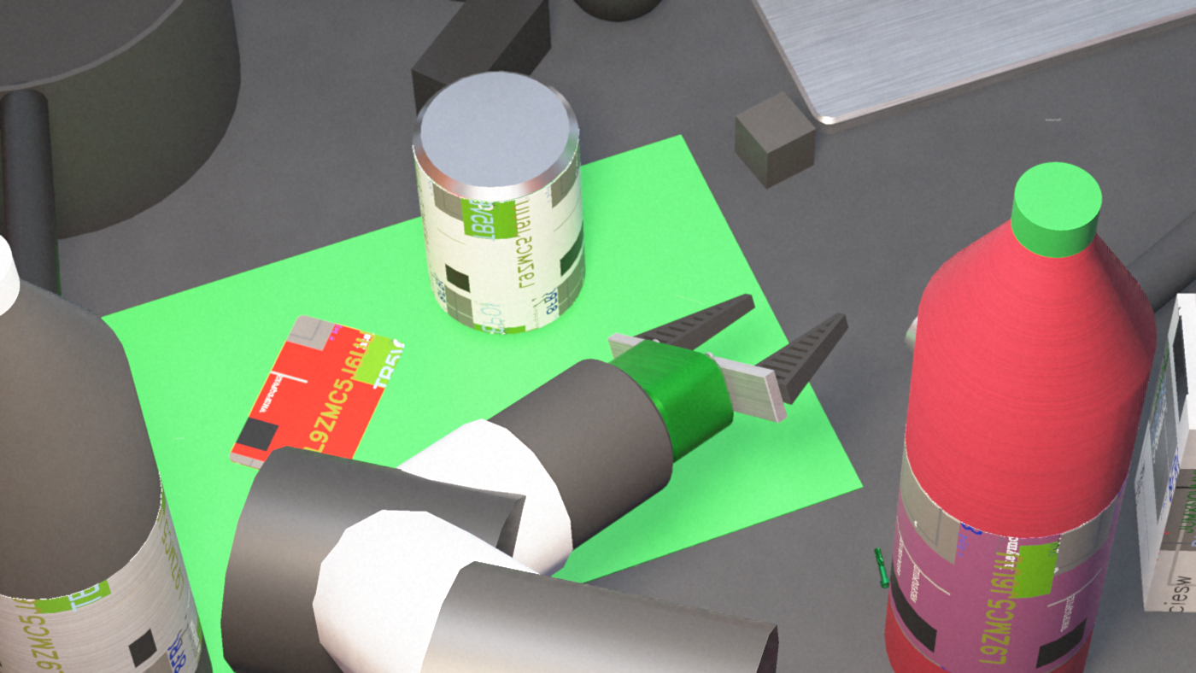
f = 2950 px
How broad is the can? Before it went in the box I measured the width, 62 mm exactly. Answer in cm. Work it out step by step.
Actual size = 6.2 cm (from the question)
There's nothing to calculate: the width is 6.2 cm.
